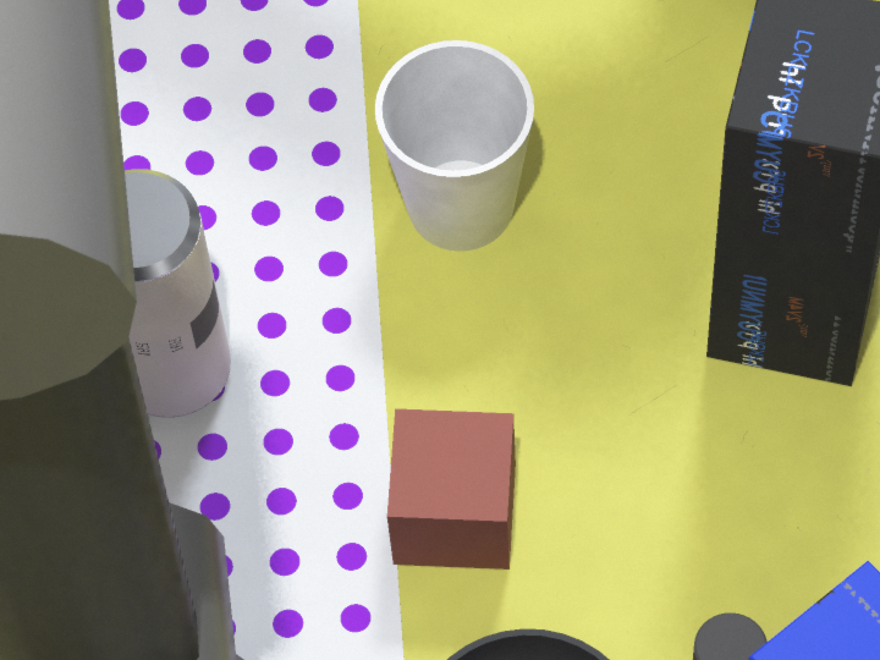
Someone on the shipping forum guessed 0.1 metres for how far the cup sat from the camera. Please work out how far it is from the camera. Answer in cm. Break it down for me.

Real span ≈ 9.5 cm
Opposite edges: (431, 44), (499, 234)
Span in pixels = sqrt((499 - 431)^2 + (234 - 44)^2) = 202 px
Focal length ≈ 3170 px
Distance = focal length * real span / span in pixels = 3170 * 9.5 / 202 = 149.1 cm
